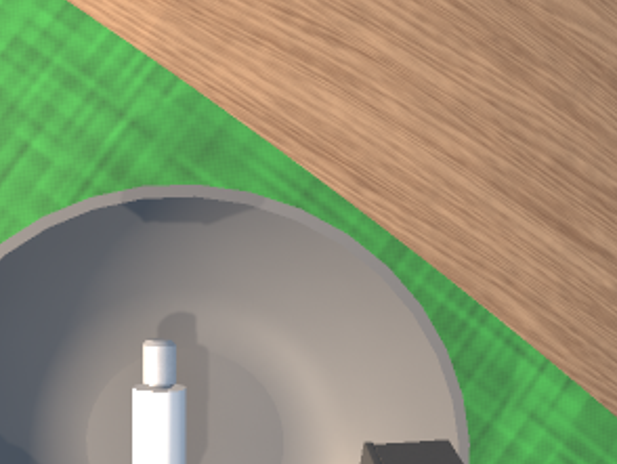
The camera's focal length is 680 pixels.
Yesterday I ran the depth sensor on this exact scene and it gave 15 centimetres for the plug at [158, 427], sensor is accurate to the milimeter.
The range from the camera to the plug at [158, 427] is 15 centimetres.
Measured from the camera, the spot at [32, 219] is 16.4 centimetres away.
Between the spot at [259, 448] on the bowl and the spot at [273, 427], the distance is 0.7 centimetres.
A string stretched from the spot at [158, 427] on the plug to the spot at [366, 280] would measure 5.8 centimetres.
